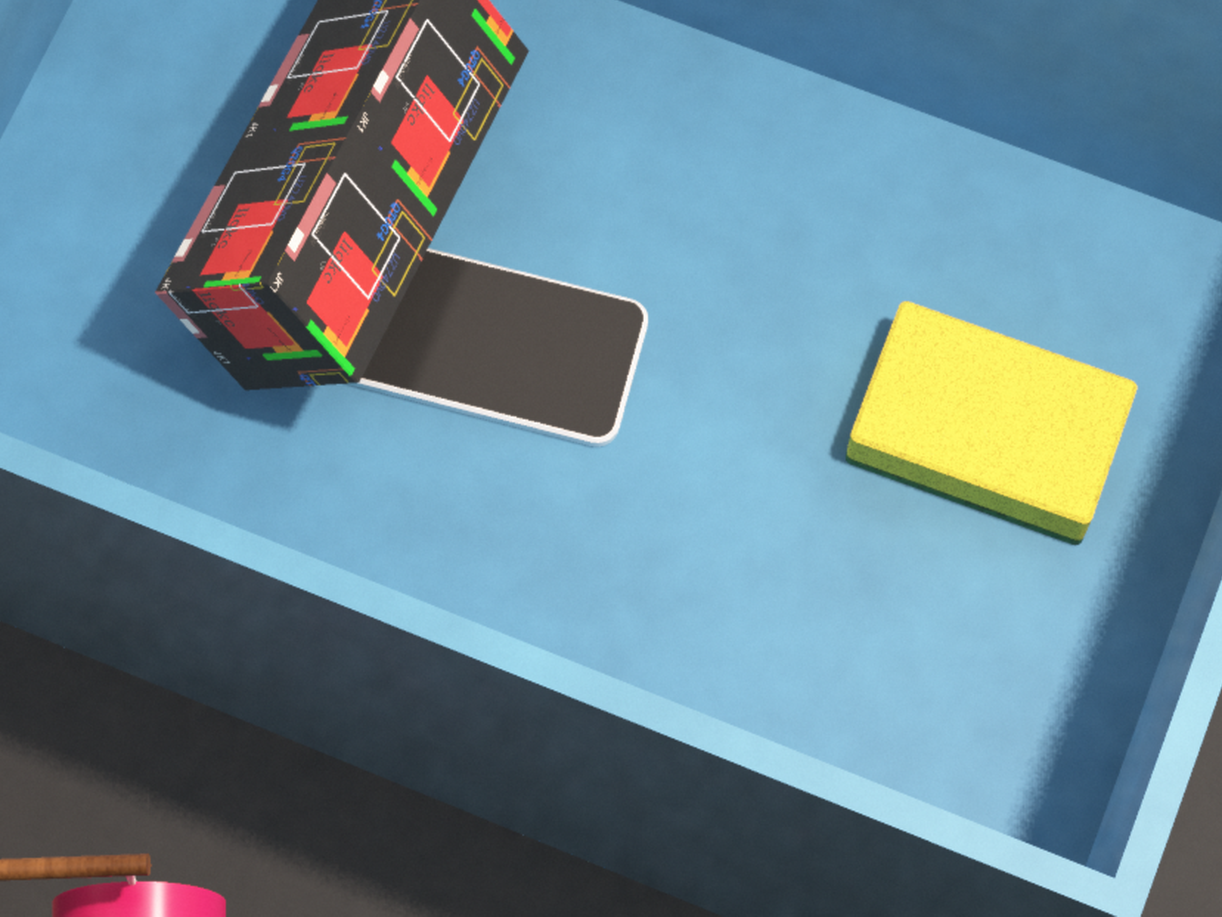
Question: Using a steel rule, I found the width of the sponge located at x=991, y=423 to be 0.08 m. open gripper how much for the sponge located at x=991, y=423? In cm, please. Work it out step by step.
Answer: Actual size = 8.0 cm (as stated)
No estimate is needed, so the answer is 8.0 cm.
